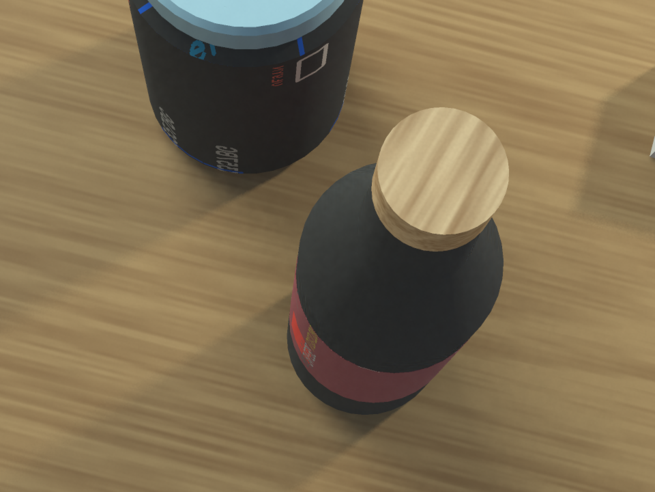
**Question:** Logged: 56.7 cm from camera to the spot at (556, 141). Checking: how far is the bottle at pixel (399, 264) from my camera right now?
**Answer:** ~35.3 cm

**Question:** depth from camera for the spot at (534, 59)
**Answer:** ~57.5 cm

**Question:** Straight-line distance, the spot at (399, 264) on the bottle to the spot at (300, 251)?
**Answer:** ~6.1 cm

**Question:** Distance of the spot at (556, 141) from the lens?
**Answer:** 56.7 cm

